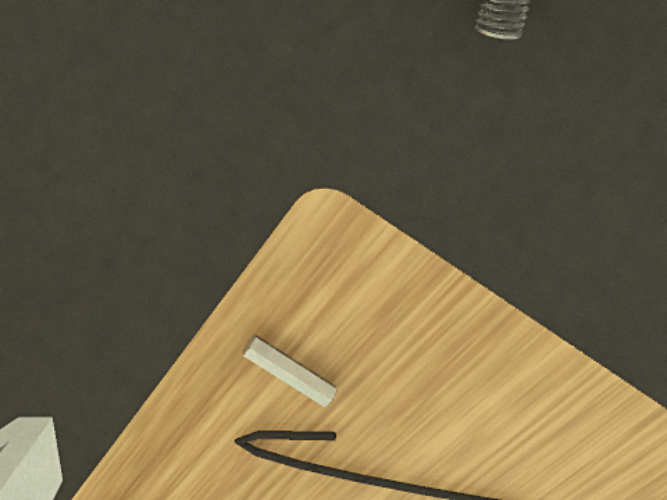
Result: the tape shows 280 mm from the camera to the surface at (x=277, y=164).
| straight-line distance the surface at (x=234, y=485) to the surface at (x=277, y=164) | 182 mm |
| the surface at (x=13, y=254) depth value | 321 mm |
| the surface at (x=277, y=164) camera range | 280 mm |
